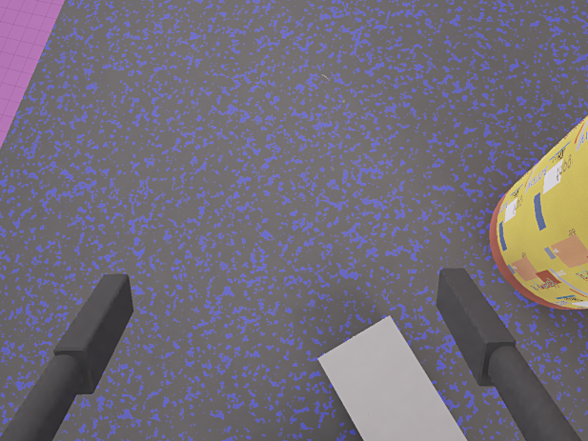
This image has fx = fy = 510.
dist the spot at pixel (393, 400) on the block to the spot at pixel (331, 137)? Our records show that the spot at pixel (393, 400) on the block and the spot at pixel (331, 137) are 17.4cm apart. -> 17.4cm
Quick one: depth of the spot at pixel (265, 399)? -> 32cm
